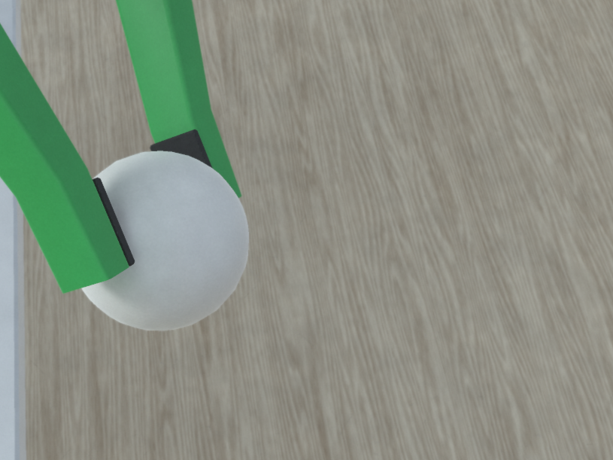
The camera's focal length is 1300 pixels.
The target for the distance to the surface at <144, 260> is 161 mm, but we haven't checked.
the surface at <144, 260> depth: 290 mm.
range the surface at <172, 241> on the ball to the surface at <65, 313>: 1575 mm.
